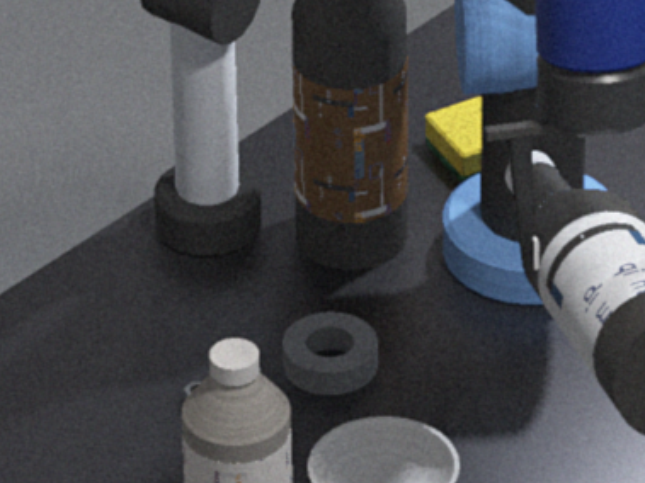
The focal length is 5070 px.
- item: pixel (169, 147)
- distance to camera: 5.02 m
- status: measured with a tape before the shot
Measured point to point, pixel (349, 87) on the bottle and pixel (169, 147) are 1.7 m apart.
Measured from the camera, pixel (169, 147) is 5.02 m away.
